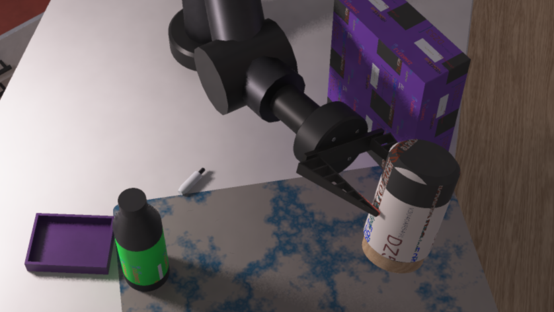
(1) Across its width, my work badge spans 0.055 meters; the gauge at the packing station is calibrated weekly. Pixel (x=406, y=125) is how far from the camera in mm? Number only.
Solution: 1083
